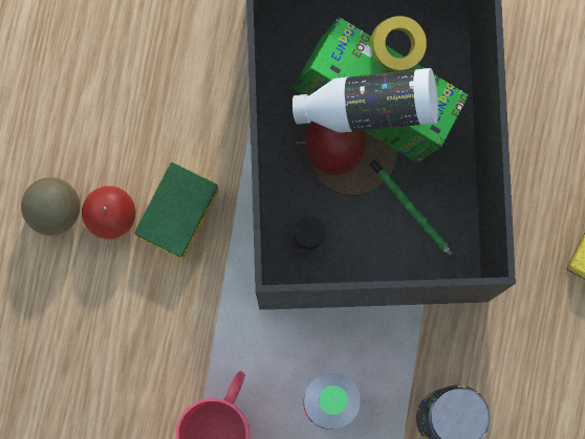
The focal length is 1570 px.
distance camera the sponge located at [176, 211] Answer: 1.76 metres
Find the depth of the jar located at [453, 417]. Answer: 1.61 metres
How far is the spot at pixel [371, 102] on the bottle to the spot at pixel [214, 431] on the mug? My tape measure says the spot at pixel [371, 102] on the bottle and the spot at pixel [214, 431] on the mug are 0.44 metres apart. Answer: 0.44 metres
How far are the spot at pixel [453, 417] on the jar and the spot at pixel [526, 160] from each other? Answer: 0.36 metres
